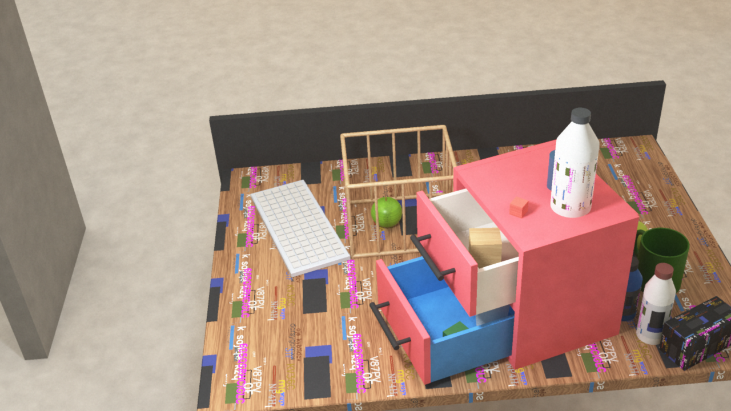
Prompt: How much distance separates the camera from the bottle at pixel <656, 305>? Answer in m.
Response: 1.56

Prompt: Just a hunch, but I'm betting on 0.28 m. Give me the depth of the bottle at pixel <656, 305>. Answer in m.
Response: 1.56

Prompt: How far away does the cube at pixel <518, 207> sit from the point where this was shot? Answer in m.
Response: 1.48

